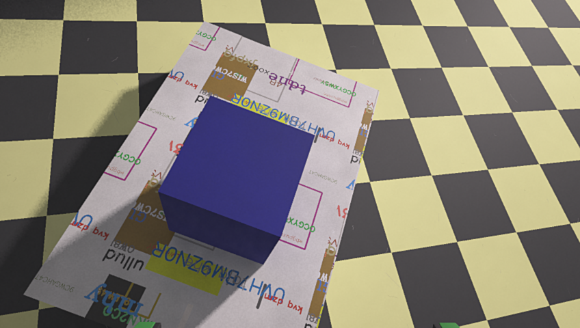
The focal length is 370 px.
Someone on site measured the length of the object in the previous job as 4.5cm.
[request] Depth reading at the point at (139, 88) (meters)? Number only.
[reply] 0.265
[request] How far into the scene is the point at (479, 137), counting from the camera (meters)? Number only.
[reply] 0.307
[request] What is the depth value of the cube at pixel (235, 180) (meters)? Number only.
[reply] 0.157
